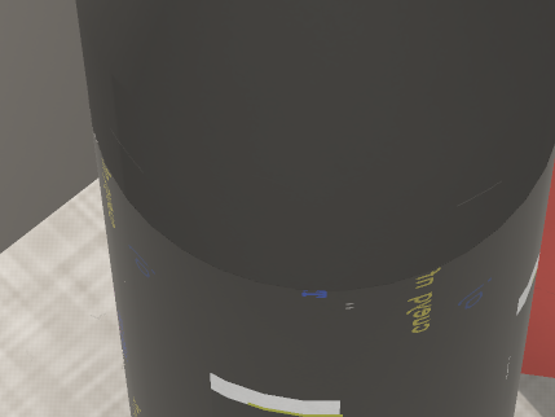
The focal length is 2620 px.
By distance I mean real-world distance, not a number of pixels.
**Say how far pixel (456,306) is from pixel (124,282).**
0.059 m

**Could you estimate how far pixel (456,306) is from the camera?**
0.417 m

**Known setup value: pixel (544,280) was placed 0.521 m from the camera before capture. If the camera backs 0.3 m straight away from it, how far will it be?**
0.821 m

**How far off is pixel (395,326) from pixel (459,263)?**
0.017 m

